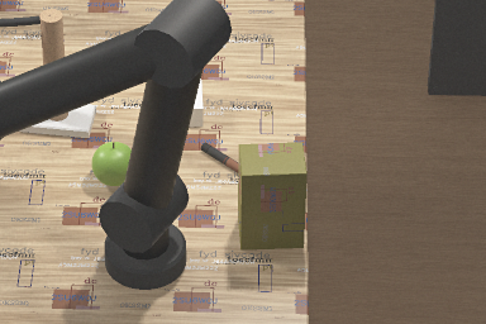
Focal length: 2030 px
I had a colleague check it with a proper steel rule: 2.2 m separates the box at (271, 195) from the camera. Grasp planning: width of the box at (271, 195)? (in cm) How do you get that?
Distance from the camera = 220.0 cm (given)
Endpoints: (238, 196), (305, 196)
Span in pixels = 305 - 238 = 67 px
Actual span = distance from the camera * span in pixels / focal length = 220.0 * 67 / 2030 = 7.3 cm
